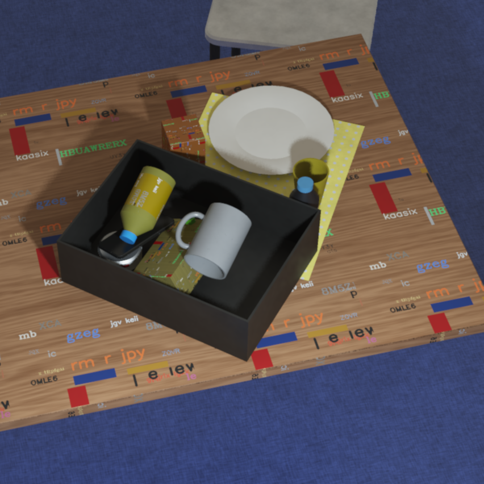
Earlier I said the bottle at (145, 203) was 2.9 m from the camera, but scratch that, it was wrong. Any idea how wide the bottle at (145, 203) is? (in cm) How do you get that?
Distance ≈ 262.2 cm
Edge pixels: (127, 198), (160, 214)
Size in the image = √((160 − 127)² + (214 − 198)²) = 37 px
Focal length ≈ 1390 px
Actual size = distance × size in the image / focal length = 262.2 × 37 / 1390 = 7.0 cm
